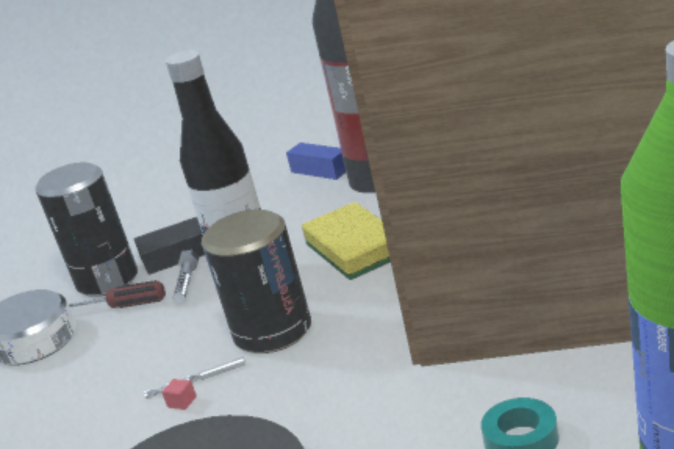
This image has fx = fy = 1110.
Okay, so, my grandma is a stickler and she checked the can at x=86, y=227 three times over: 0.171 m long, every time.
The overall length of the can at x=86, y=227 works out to 0.171 m.
